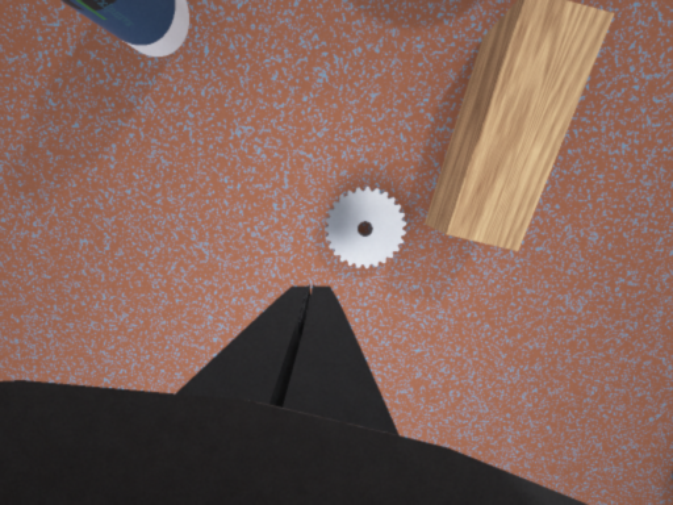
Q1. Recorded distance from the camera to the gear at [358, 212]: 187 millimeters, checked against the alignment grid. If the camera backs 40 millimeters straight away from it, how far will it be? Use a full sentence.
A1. Going by the figure you gave, it's 227 millimeters.

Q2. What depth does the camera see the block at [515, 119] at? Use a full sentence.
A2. Measured from the camera, the block at [515, 119] is 142 millimeters away.

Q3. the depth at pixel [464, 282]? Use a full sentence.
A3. In camera coordinates, pixel [464, 282] has a depth of 210 millimeters.

